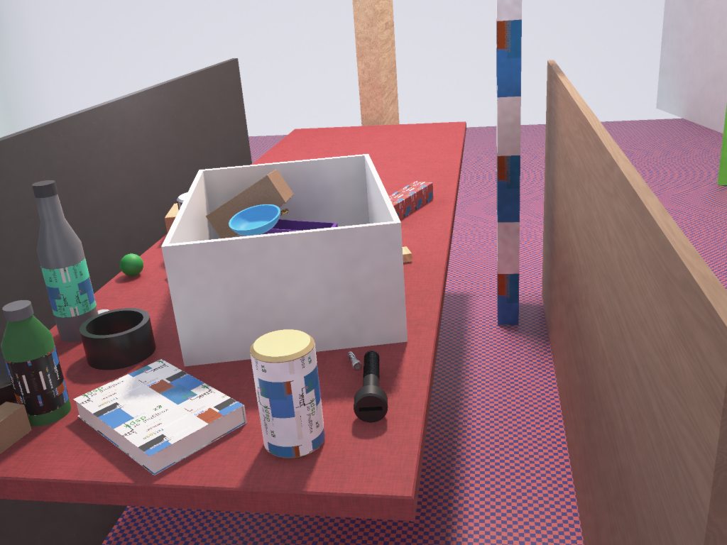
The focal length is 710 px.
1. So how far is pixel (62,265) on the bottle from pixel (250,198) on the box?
roughly 297 millimeters
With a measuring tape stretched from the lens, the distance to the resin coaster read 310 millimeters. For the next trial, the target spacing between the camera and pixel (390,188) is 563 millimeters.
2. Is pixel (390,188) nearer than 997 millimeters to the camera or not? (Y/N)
N
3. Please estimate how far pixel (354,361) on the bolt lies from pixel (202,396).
roughly 193 millimeters
